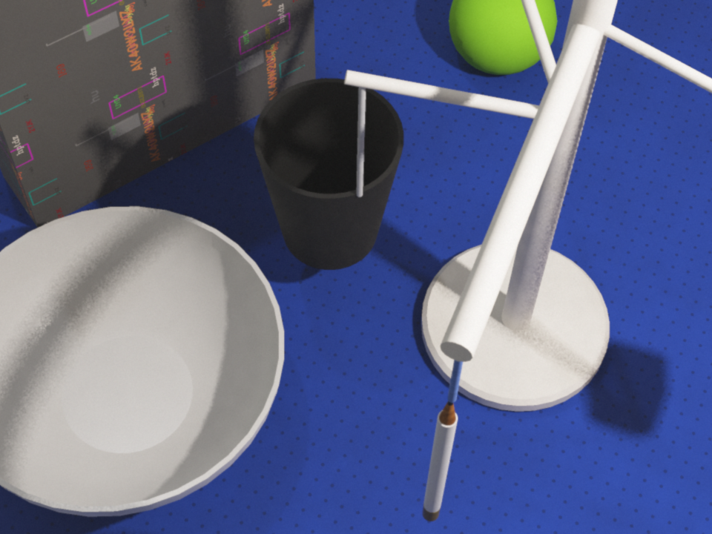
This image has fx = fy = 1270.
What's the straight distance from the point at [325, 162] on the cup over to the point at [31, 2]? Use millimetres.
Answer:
200 millimeters.
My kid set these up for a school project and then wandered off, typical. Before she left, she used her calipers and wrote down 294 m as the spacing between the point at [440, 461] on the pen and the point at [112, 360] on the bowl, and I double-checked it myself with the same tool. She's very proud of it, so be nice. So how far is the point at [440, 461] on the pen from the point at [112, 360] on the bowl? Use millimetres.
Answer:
It looks closer to 294 millimeters, so I'd double-check that 294 m.
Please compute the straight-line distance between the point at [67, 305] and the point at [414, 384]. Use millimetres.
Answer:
223 millimeters.
